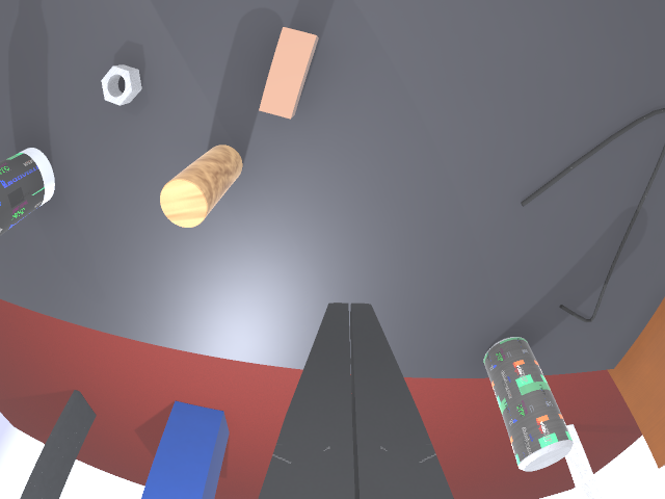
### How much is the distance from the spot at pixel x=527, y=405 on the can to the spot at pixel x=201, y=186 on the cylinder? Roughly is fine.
30cm

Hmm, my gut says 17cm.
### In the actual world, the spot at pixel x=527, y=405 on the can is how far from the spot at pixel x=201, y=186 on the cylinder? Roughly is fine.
30cm

